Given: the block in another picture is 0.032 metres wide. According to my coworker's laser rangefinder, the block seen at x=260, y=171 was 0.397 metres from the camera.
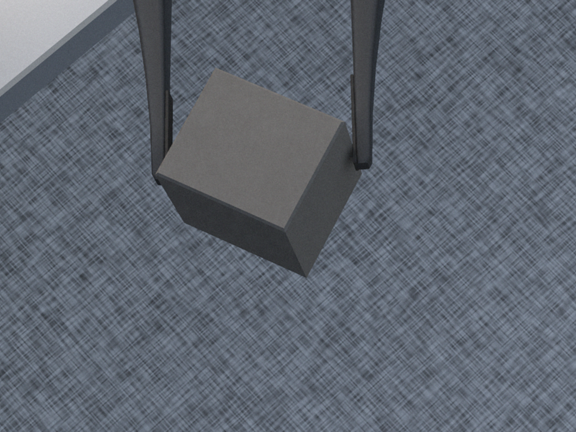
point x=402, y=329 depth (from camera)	1.176 metres
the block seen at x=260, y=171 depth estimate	0.397 metres
